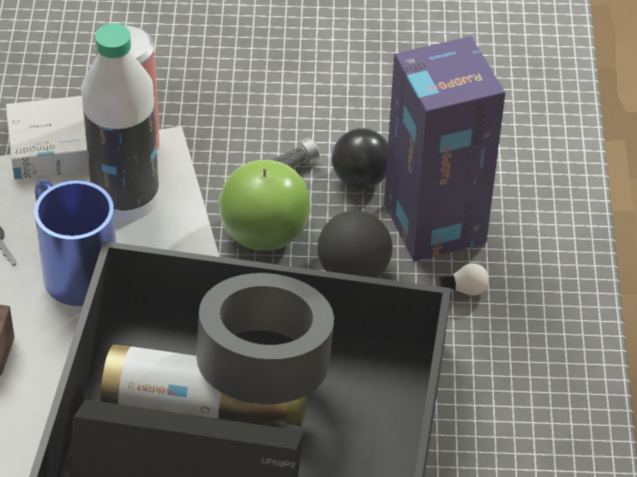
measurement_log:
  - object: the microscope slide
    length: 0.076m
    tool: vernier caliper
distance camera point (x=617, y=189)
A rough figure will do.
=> approximately 3m
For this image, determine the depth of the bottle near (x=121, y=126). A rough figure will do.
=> approximately 1.7m
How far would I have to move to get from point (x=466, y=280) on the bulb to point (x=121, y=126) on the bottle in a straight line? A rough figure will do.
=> approximately 0.3m
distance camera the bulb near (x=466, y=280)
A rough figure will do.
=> approximately 1.7m
